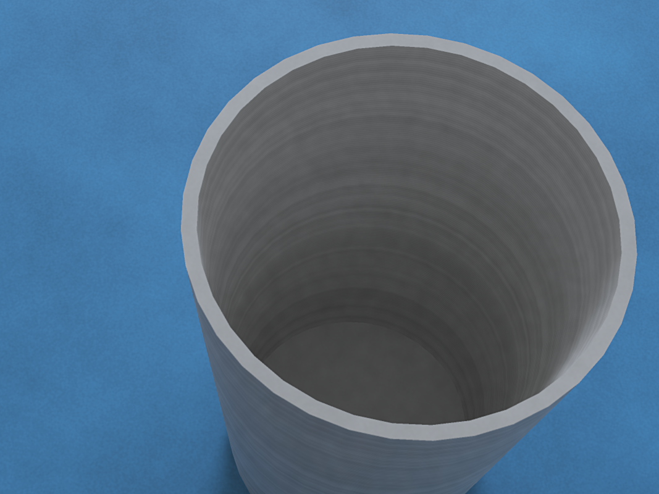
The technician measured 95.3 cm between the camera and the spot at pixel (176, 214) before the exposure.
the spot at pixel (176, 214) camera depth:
95.3 cm
